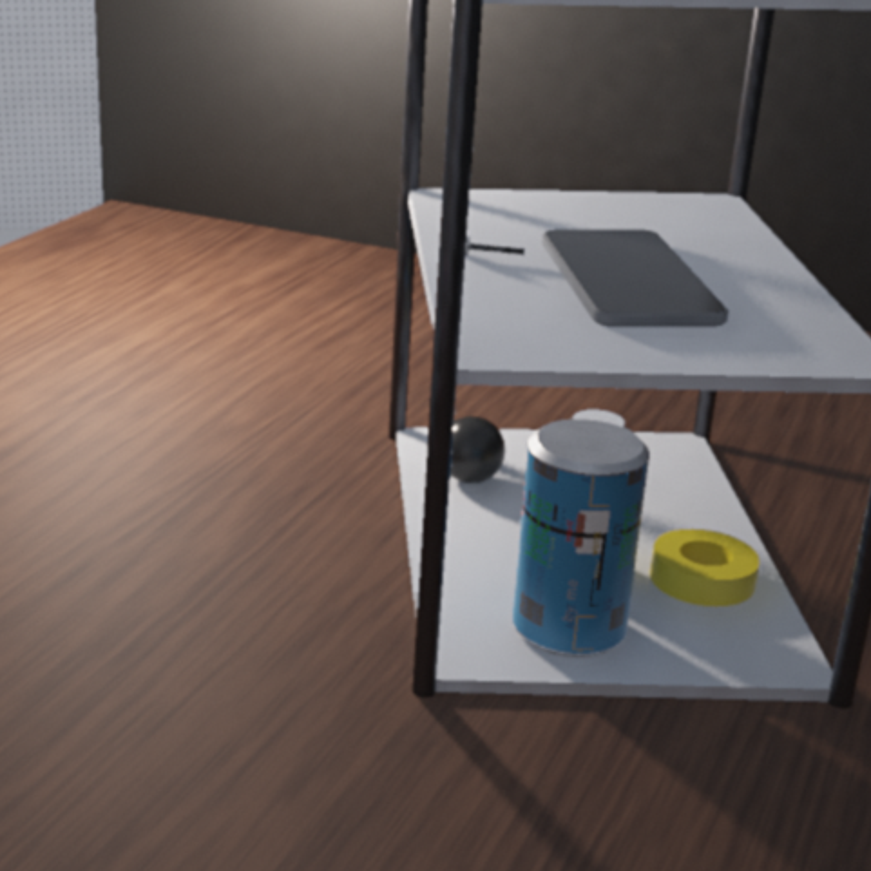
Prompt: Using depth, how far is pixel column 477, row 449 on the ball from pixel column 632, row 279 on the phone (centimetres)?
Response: They're about 20.3 cm apart.

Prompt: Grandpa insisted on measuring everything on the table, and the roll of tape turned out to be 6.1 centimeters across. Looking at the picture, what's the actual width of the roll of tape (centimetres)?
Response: According to the information above, 6.1 cm.

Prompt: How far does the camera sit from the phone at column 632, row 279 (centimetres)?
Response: The camera is 83.7 cm from the phone at column 632, row 279.

